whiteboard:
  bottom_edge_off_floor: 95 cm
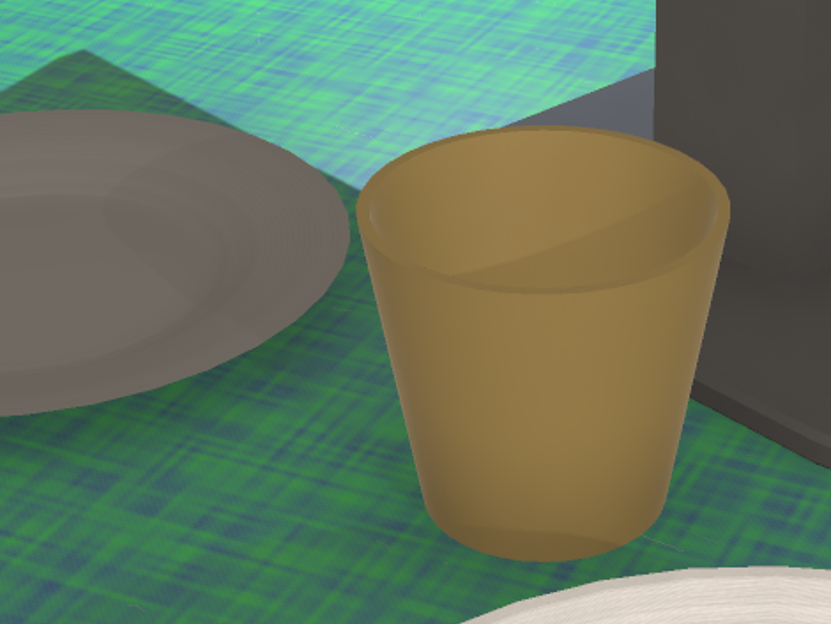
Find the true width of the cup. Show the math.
Distance from the camera: about 52.0 cm
Edge pixels: (394, 376), (709, 301)
Size in the image = sqrt((709 - 394)^2 + (376 - 301)^2) = 324 px
Focal length: about 2230 px
Physical size = distance from the camera * size in the image / focal length = 52.0 * 324 / 2230 = 7.6 cm
